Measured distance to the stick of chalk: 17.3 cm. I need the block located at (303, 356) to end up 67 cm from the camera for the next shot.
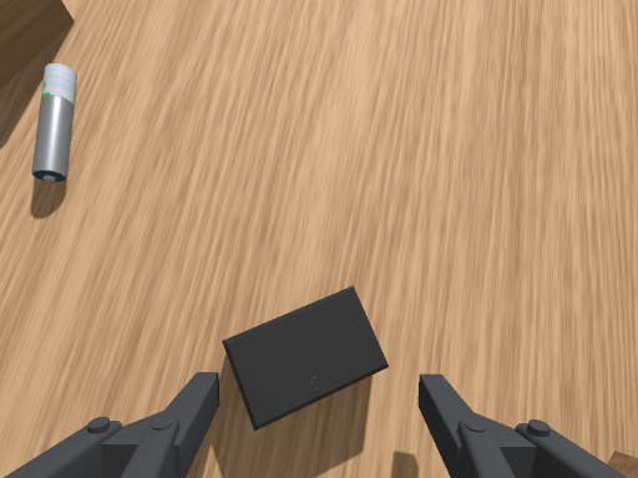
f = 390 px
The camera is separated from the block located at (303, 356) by 11.8 cm.
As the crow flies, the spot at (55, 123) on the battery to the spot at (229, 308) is 9.2 cm.
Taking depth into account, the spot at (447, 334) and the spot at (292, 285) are 6.1 cm apart.
